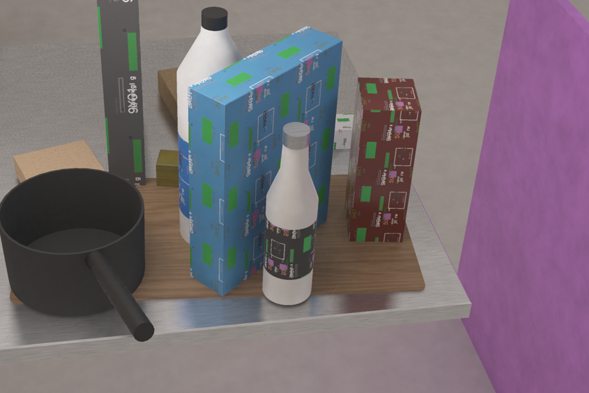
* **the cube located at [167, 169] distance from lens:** 1372 millimetres
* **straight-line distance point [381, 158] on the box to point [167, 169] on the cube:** 312 millimetres
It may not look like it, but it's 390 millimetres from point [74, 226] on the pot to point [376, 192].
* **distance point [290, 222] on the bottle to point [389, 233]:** 216 millimetres
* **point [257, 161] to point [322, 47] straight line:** 154 millimetres
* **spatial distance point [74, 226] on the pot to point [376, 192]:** 390 millimetres
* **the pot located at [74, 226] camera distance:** 1292 millimetres
